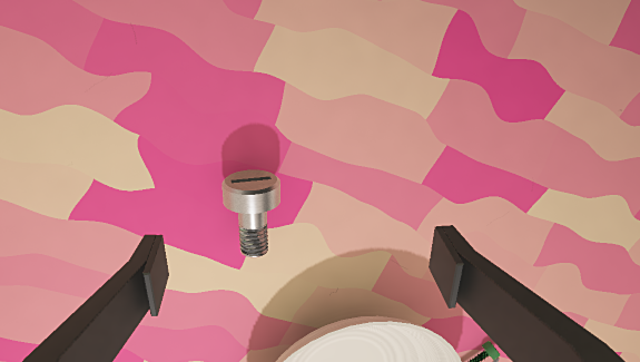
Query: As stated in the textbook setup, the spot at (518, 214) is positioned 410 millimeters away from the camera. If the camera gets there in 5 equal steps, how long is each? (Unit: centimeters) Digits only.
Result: 8.2
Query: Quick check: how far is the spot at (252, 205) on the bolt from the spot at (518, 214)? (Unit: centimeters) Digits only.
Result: 22.9
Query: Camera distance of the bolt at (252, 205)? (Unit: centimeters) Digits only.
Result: 29.9
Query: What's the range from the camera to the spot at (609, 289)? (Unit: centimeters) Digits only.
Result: 47.4
